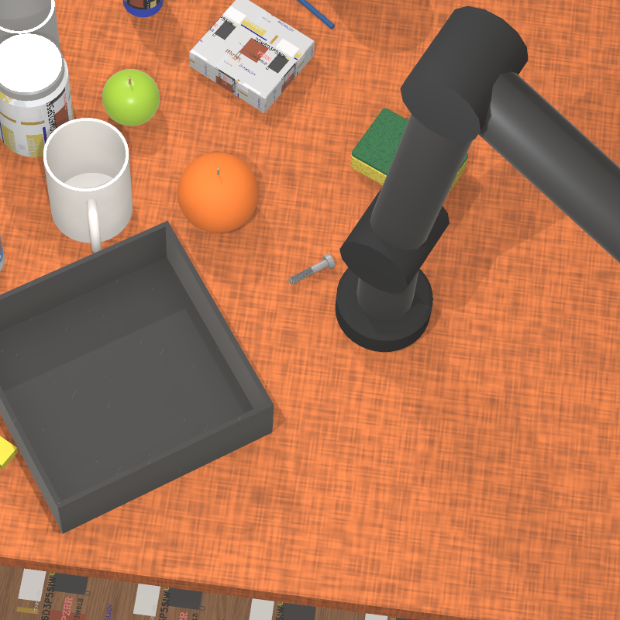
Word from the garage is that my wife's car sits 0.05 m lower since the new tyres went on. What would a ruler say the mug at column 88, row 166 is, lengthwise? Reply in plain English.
The true length of the mug at column 88, row 166, not its pixel size, is 0.14 m.
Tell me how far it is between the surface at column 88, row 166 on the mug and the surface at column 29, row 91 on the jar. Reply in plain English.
Measured in 3D, the distance from the surface at column 88, row 166 on the mug to the surface at column 29, row 91 on the jar is 0.12 m.
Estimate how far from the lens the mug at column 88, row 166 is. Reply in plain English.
The range from the camera to the mug at column 88, row 166 is 2.17 m.
